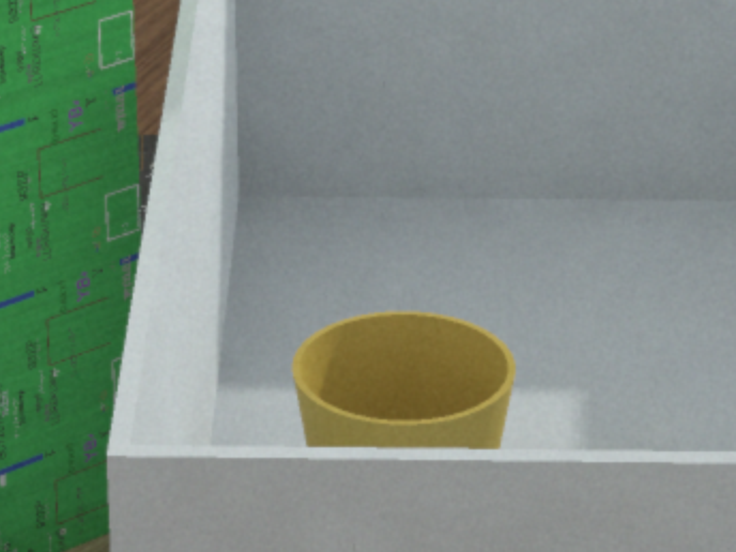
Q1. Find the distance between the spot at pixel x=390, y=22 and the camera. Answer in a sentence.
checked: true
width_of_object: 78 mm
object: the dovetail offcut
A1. Seen from the camera, the spot at pixel x=390, y=22 lies at a depth of 1674 mm.

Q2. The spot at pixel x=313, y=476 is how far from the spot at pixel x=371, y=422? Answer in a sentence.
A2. The segment joining the spot at pixel x=371, y=422 and the spot at pixel x=313, y=476 has a length of 264 mm.

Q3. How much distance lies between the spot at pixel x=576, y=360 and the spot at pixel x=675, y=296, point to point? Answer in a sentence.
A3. A straight line from the spot at pixel x=576, y=360 to the spot at pixel x=675, y=296 would be 78 mm long.

